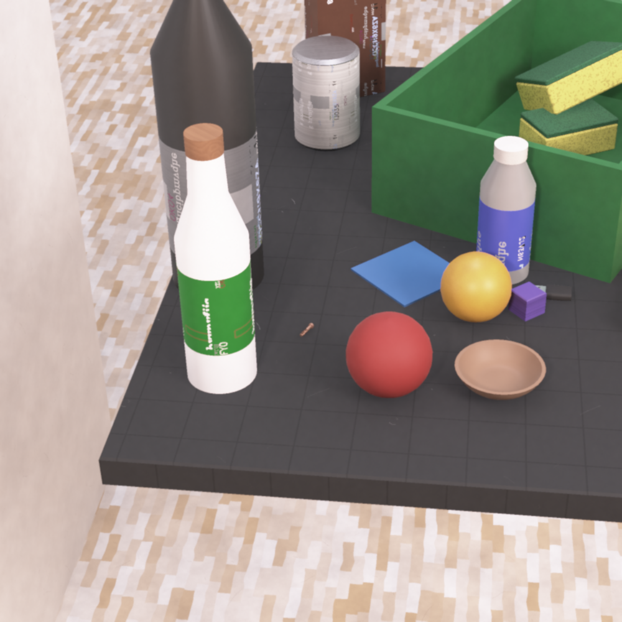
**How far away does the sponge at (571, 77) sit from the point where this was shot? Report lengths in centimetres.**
139.7

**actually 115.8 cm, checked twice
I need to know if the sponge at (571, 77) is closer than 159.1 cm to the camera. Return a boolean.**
True

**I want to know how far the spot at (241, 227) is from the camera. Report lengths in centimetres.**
84.1

